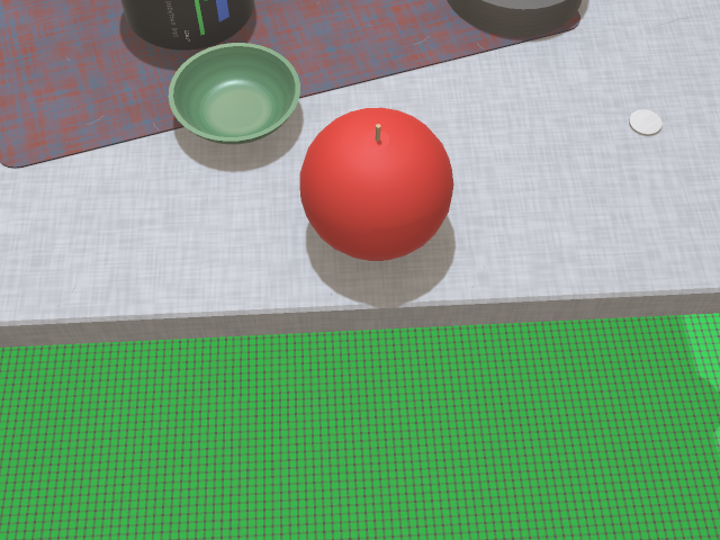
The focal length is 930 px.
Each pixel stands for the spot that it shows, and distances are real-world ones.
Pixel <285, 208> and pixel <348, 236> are 77 millimeters apart.
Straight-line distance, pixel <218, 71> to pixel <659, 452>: 907 millimeters.
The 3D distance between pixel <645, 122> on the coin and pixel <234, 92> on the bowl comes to 257 millimeters.
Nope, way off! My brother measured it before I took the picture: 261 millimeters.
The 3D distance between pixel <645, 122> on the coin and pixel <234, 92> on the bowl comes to 261 millimeters.
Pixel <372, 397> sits 1310 millimeters from the camera.
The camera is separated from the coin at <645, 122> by 585 millimeters.
